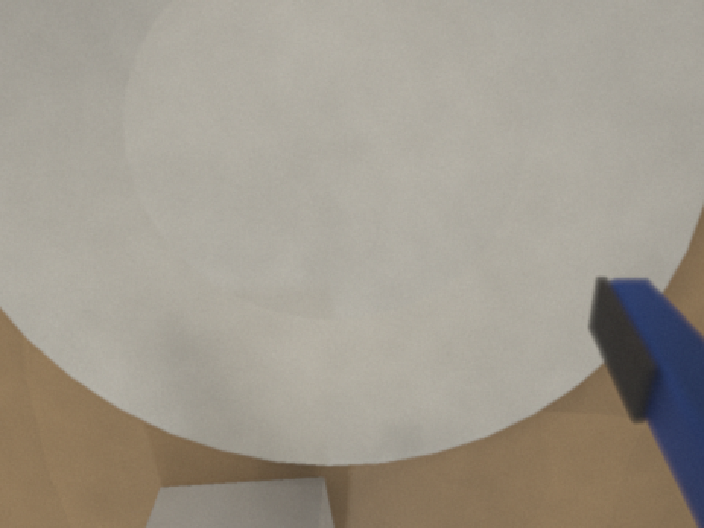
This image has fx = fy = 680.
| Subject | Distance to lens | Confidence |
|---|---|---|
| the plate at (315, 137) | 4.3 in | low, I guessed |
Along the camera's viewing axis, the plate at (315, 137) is 6 in out.
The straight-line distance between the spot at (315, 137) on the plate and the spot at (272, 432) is 3.1 in.
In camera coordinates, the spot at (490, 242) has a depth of 6.5 in.
